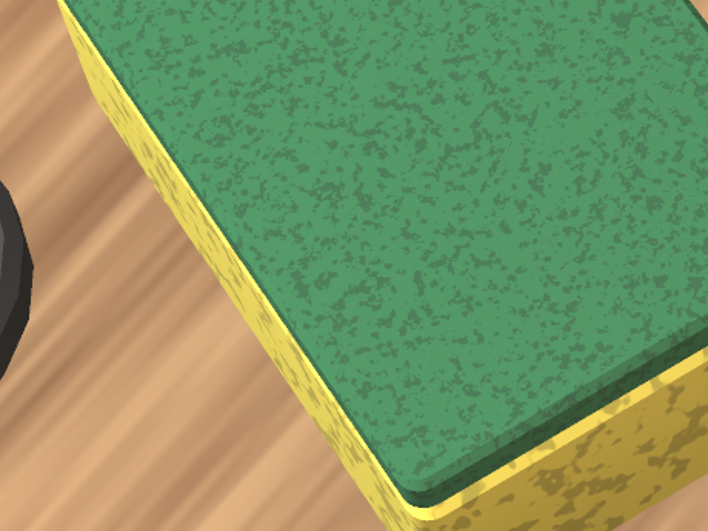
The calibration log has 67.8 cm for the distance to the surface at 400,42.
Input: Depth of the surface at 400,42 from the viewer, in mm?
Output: 678 mm.
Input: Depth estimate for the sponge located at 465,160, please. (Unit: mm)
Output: 667 mm.
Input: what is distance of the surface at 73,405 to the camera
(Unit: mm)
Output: 699 mm.
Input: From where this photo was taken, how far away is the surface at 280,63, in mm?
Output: 679 mm.
